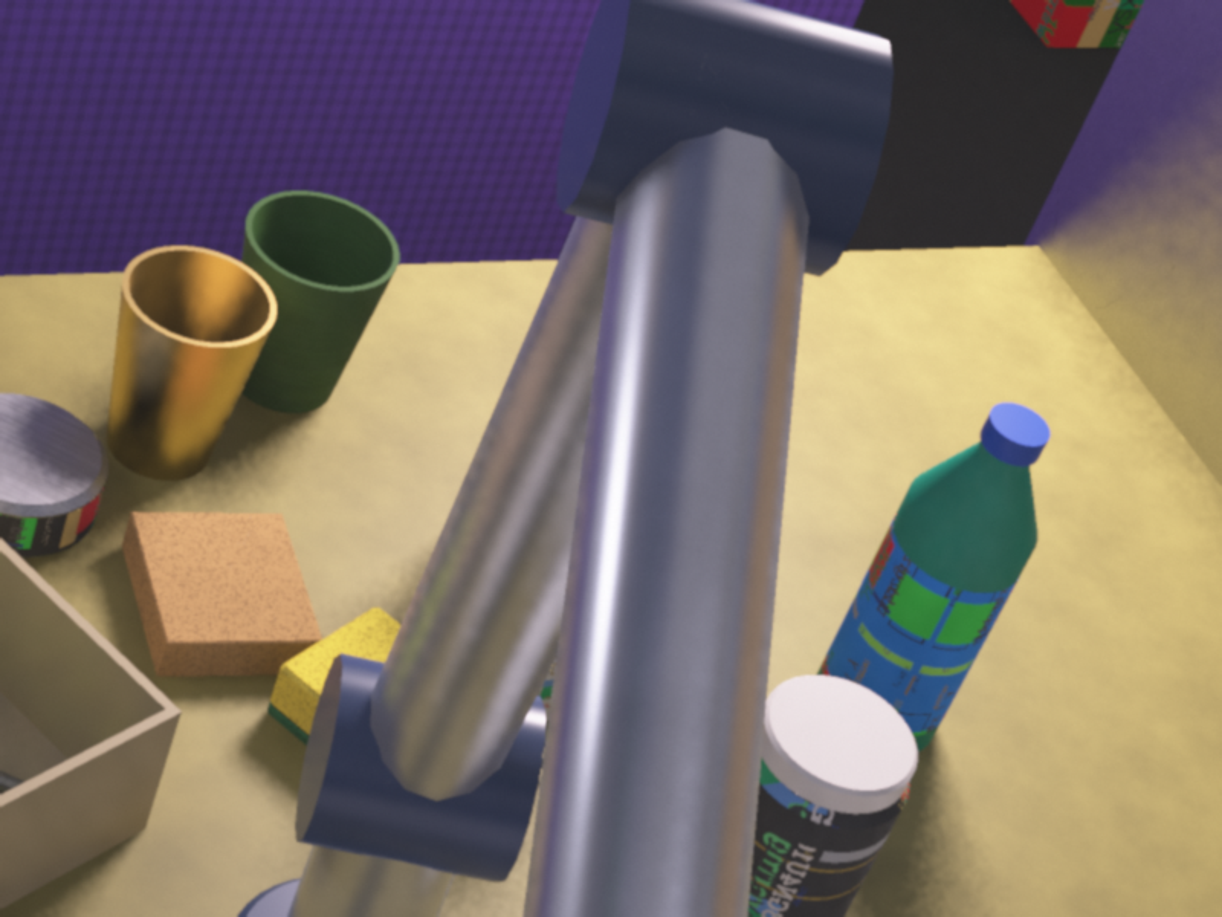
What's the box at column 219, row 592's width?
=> 0.08 meters
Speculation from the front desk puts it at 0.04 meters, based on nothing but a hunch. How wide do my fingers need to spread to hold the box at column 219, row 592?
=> 0.08 meters
